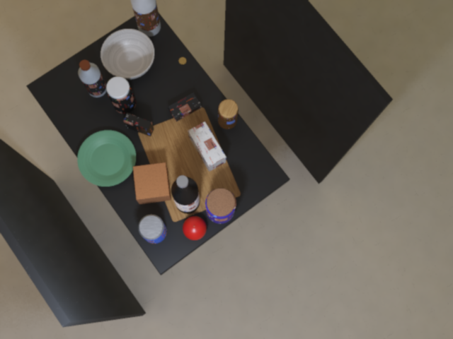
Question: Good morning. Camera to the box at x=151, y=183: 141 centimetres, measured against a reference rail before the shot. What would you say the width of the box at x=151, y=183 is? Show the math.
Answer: Depth = 141.0 cm (given)
Endpoints: (134, 185), (169, 181)
Apparent size = √((169 − 134)² + (185 − 181)²) = 35 px
Focal length ≈ 570 px
True size = depth × apparent size / focal length = 141.0 × 35 / 570 = 8.7 cm
